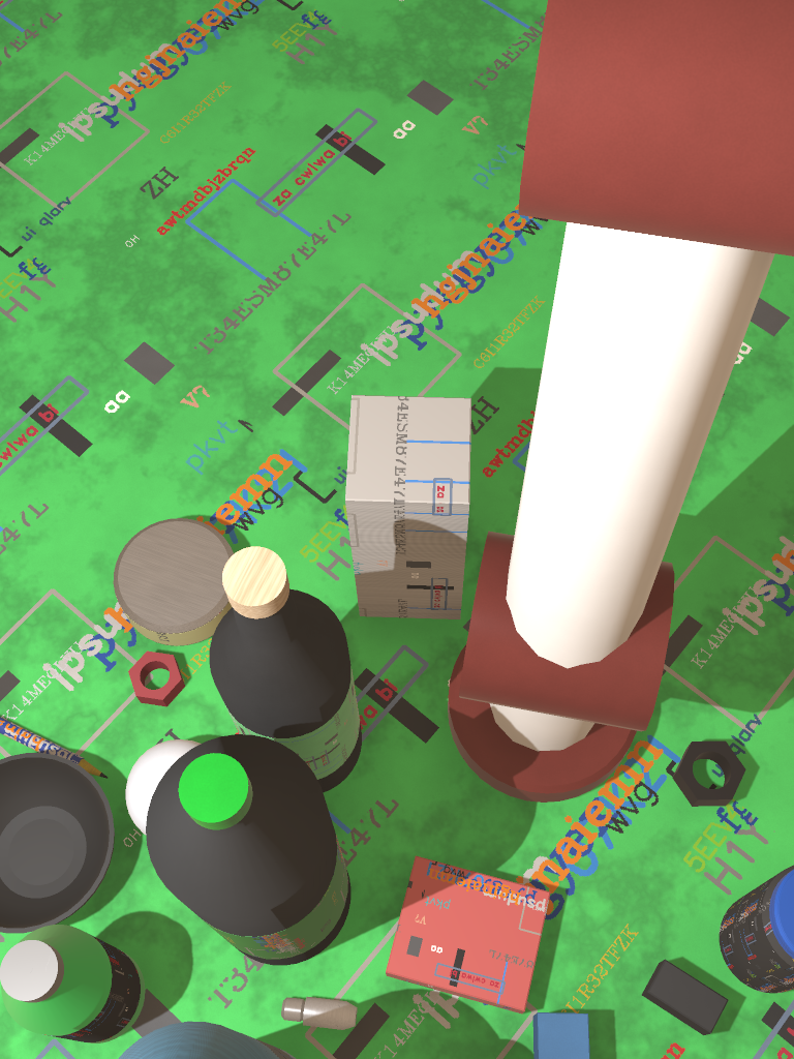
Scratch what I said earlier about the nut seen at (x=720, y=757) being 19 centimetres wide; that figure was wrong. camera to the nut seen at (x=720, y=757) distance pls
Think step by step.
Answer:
Actual size ≈ 3.9 cm
Edges: (681, 760), (737, 787)
Apparent size = √((737 − 681)² + (787 − 760)²) = 62 px
Focal length ≈ 1320 px
Distance from the camera = focal length × actual size / apparent size = 1320 × 3.9 / 62 = 83.0 cm
